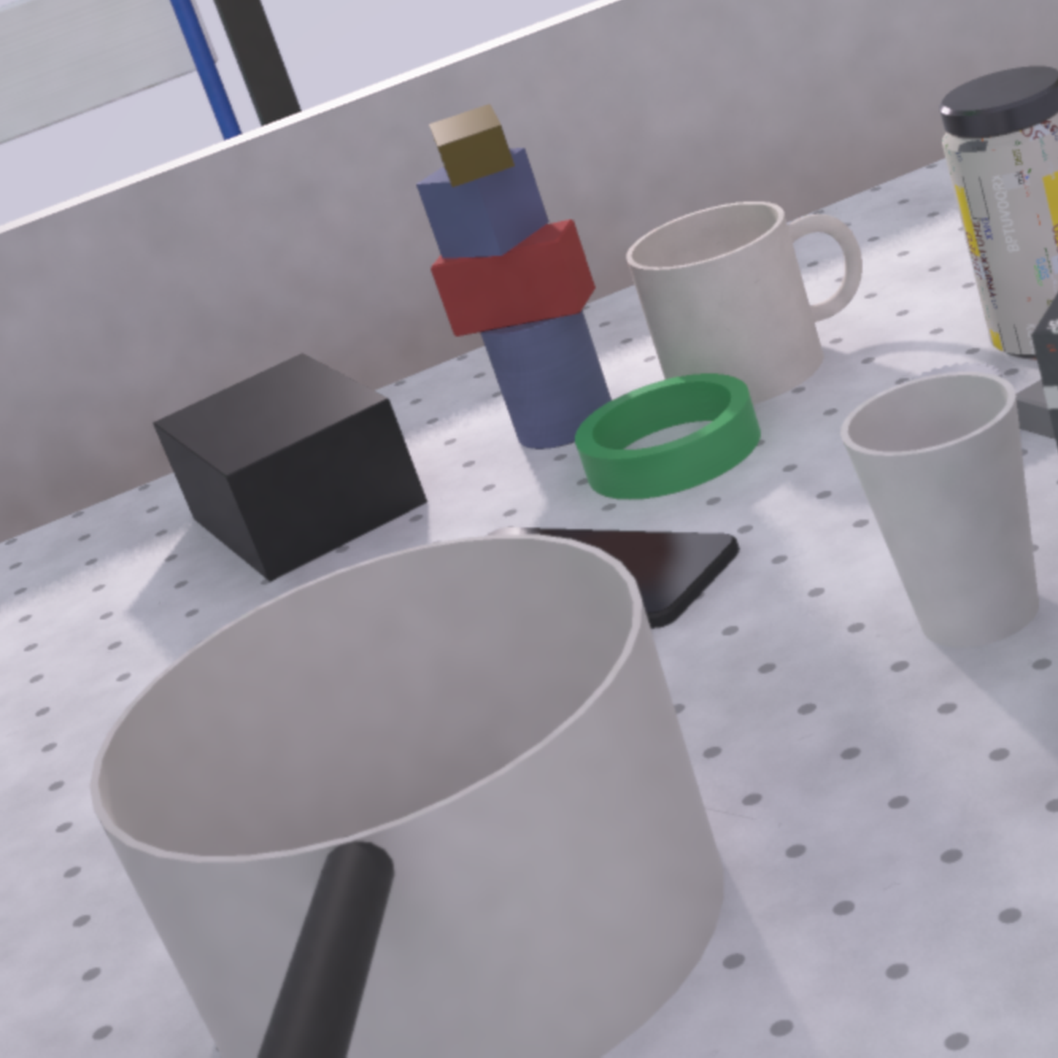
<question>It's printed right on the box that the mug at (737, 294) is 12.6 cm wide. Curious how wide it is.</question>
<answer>12.6 cm</answer>
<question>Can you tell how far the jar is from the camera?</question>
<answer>The depth is 105.4 cm.</answer>
